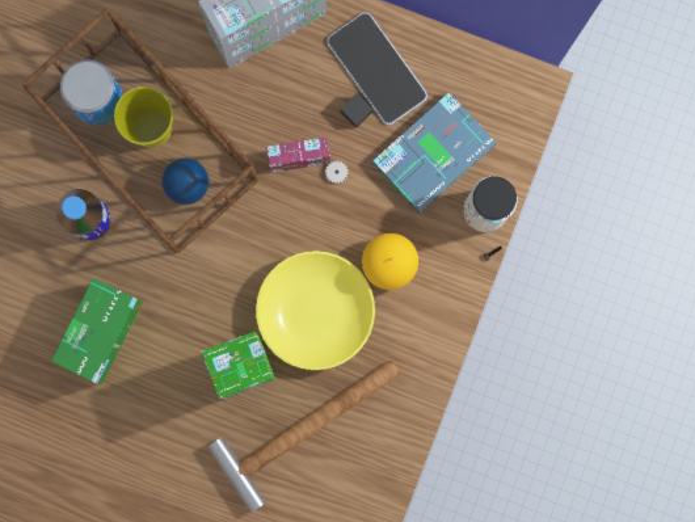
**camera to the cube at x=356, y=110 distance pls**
~2.39m

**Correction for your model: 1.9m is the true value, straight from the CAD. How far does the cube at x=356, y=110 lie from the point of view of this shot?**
1.9m

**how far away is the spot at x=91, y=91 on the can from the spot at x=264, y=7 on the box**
~0.22m

